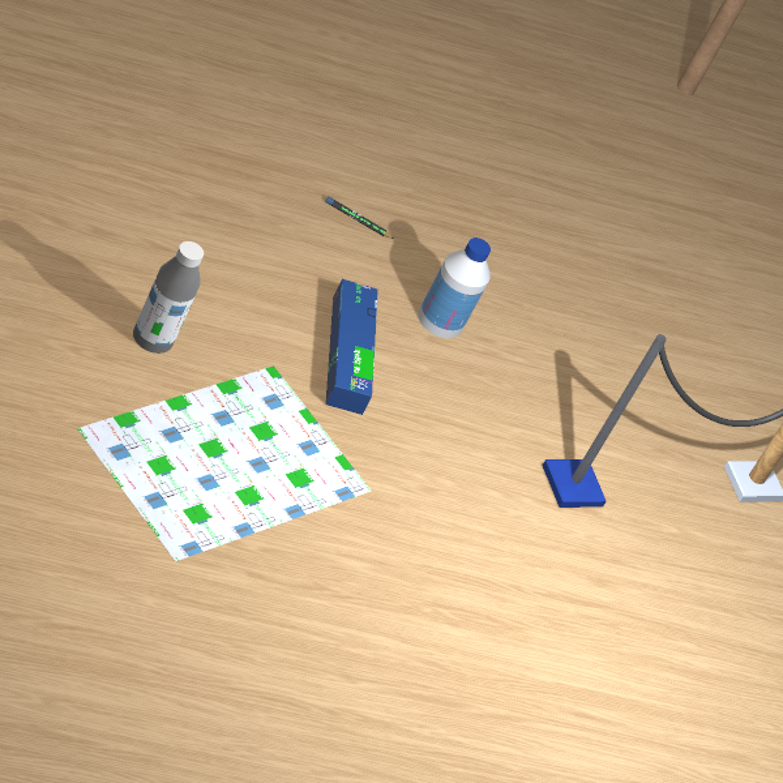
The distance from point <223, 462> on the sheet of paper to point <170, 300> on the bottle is 0.2 m.
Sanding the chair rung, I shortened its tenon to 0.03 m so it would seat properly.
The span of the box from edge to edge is 0.05 m.
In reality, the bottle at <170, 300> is 0.05 m wide.
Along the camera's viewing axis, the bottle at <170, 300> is 3.77 m out.
